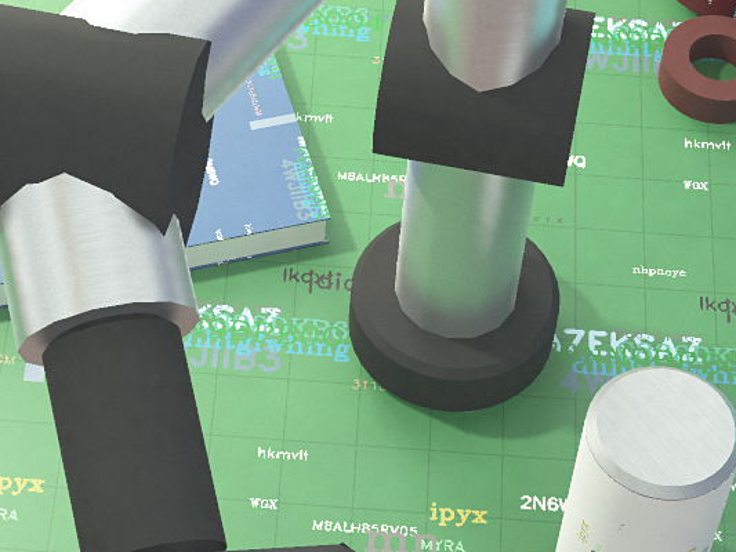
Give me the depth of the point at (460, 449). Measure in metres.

1.166 m

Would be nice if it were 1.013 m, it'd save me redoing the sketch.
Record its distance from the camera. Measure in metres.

1.166 m

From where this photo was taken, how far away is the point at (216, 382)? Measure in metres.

1.181 m

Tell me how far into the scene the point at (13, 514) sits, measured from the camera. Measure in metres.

1.133 m

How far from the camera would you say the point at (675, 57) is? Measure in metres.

1.292 m

